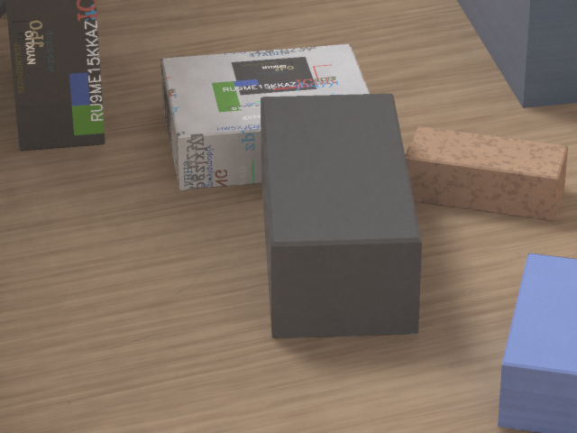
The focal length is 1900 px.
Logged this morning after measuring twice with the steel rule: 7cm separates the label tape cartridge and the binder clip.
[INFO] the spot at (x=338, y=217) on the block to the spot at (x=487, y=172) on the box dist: 9.8cm
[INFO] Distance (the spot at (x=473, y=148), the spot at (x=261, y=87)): 9.9cm
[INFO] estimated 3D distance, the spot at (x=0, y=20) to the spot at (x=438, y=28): 21.6cm
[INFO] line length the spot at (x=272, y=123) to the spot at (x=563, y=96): 16.5cm
